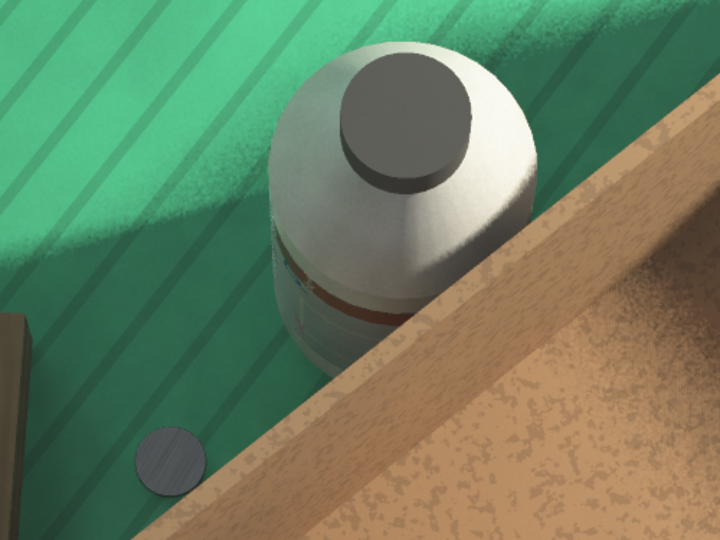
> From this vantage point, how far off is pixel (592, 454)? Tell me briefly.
The range from the camera to pixel (592, 454) is 104.6 cm.
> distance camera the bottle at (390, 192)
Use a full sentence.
Along the camera's viewing axis, the bottle at (390, 192) is 93.4 cm out.
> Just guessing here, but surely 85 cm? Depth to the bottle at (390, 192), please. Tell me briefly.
The camera depth at the bottle at (390, 192) is 93.4 cm.
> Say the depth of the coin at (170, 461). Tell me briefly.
The depth of the coin at (170, 461) is 104.5 cm.
